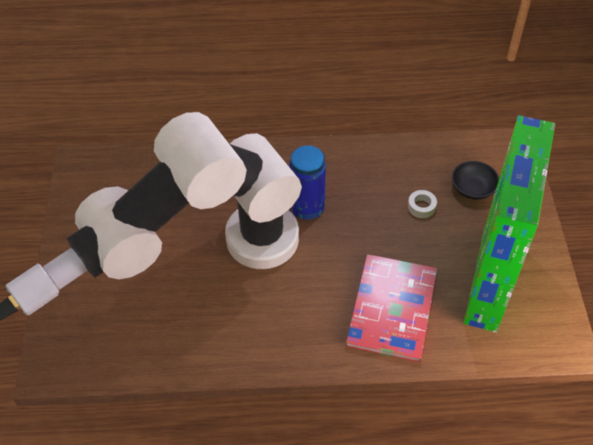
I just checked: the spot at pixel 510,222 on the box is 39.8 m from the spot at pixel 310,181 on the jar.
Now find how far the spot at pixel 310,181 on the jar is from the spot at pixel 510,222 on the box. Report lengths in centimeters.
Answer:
I think there's been a mix-up: it looks like 39.8 centimetres, not 39.8 m.
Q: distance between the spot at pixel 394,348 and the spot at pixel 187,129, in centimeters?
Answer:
49.1 centimetres
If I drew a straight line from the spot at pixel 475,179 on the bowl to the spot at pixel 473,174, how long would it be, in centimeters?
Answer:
1.2 centimetres
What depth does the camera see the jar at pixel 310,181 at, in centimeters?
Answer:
143 centimetres
